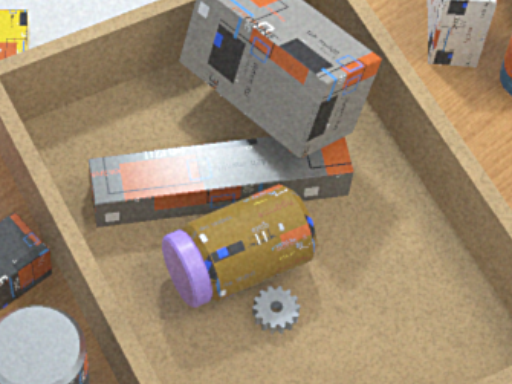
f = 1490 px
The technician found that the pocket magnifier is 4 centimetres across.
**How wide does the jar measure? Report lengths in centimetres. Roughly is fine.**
6 centimetres

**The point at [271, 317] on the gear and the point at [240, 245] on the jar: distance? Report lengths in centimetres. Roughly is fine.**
6 centimetres

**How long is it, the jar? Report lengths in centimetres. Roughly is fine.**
11 centimetres

